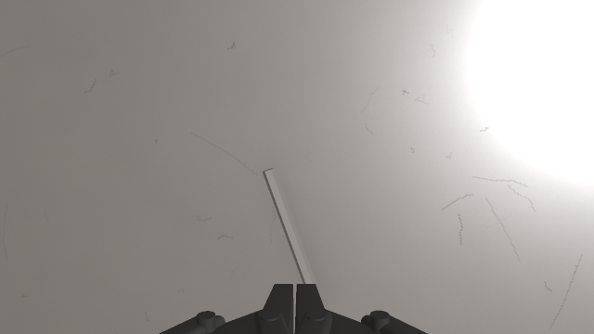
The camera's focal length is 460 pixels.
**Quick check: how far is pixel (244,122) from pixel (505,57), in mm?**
103 mm

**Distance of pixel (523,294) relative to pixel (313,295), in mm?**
102 mm

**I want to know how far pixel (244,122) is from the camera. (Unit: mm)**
180 mm

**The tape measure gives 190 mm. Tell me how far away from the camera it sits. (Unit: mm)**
190 mm

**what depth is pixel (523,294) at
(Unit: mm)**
191 mm

